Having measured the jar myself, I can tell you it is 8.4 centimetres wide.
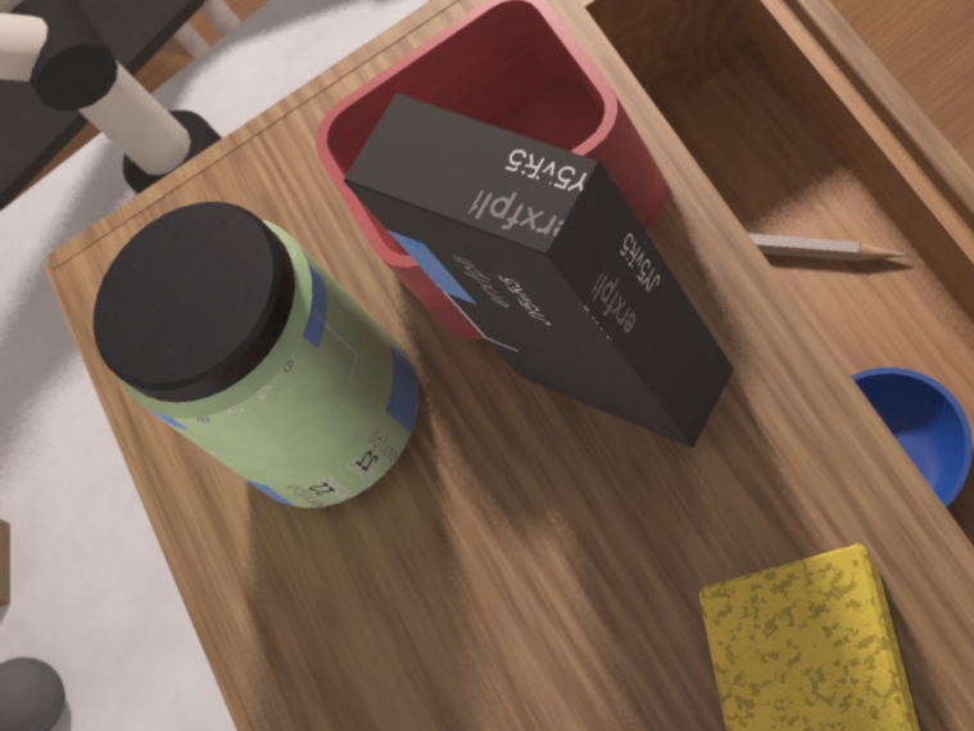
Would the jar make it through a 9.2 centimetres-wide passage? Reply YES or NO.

YES

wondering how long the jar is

14.5 centimetres

